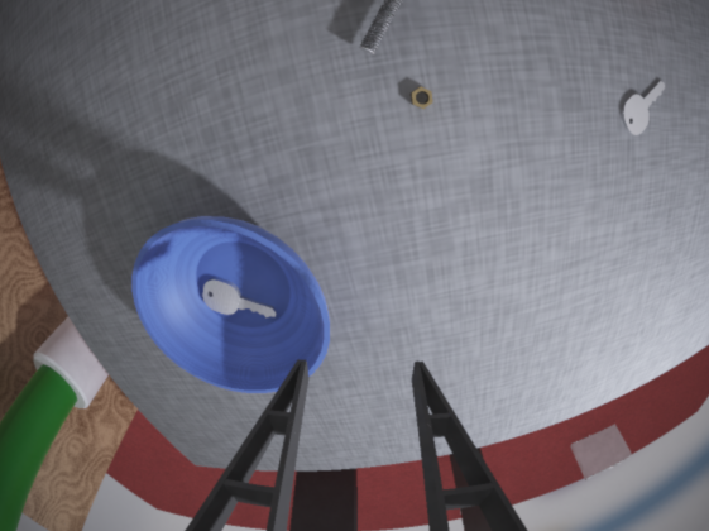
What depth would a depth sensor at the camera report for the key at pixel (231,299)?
about 18.4 centimetres

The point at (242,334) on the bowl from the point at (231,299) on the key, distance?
about 2.9 centimetres

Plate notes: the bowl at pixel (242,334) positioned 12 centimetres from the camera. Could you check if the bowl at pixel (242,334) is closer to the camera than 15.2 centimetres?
yes

